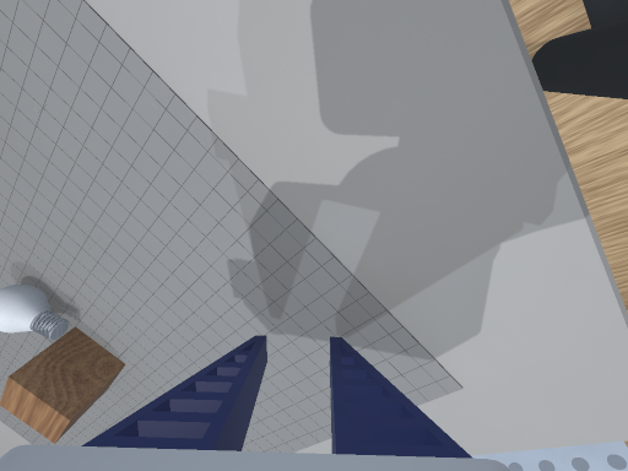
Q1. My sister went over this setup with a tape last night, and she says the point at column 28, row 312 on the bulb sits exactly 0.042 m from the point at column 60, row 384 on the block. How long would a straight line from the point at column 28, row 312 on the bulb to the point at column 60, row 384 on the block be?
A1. Based on your figure, 0.042 m.

